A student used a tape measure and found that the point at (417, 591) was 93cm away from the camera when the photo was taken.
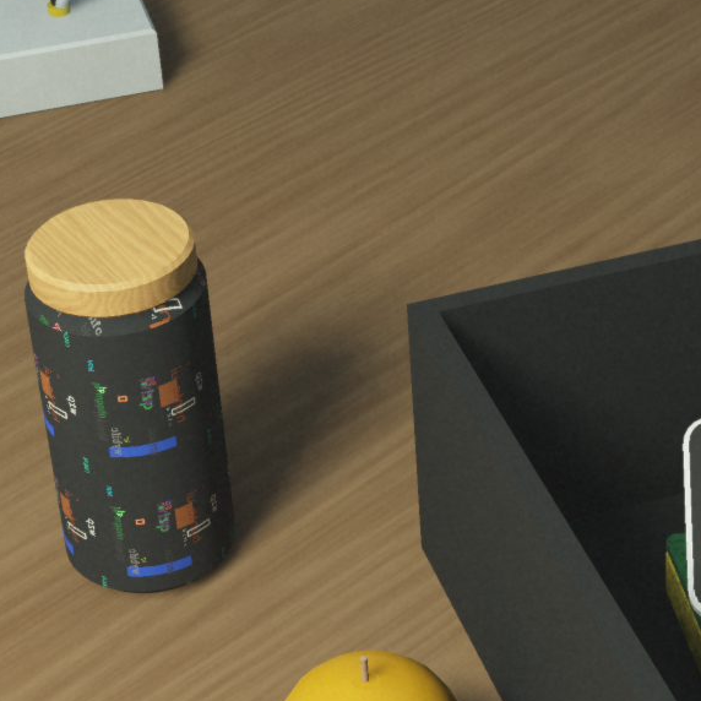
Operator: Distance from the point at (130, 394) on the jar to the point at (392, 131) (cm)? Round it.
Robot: 37cm.
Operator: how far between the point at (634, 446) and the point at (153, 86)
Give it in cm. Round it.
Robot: 41cm.
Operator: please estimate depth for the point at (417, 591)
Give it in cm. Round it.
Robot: 93cm.
